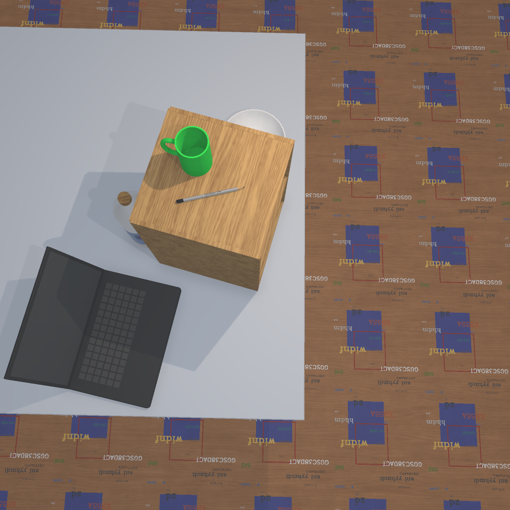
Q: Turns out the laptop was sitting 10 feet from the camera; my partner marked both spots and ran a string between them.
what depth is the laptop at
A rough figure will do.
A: 10 feet
